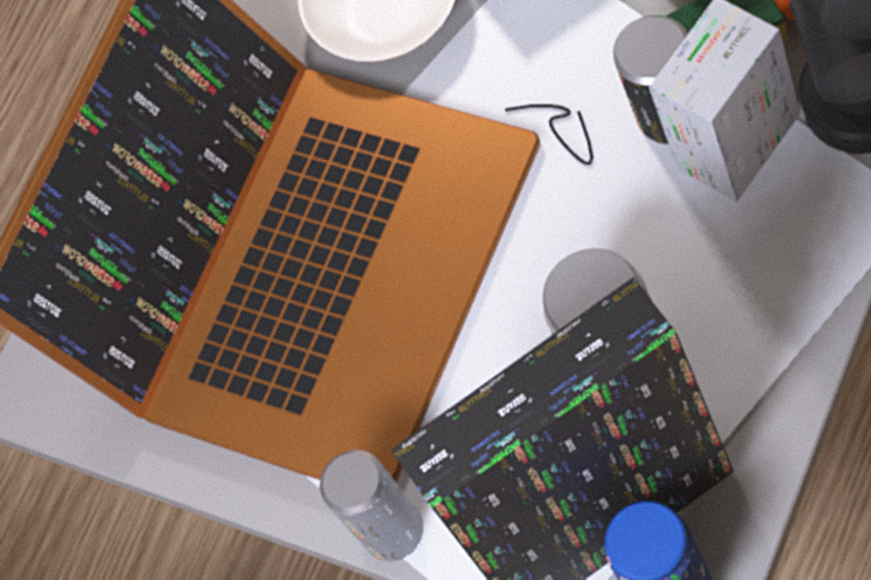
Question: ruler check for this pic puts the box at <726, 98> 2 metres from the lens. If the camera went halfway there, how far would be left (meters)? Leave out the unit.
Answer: 1

